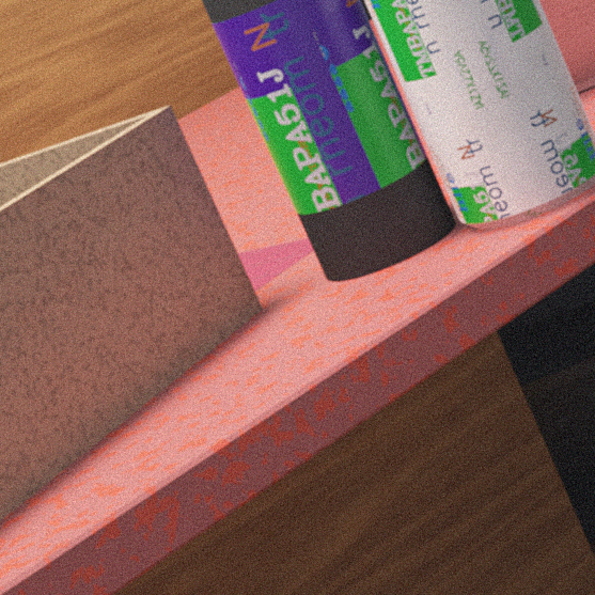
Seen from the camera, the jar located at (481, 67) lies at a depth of 39.8 inches.
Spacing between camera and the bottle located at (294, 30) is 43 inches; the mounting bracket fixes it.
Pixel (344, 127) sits 43.5 inches from the camera.
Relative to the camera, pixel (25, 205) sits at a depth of 40.5 inches.
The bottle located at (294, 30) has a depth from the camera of 43 inches.
